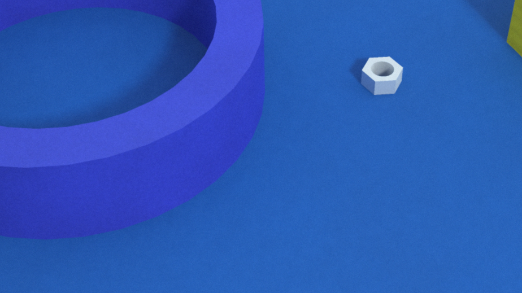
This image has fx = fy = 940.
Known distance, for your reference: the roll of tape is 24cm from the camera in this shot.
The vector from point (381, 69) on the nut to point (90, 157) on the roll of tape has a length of 10.6cm.
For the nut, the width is 1.3cm.
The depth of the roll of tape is 24cm.
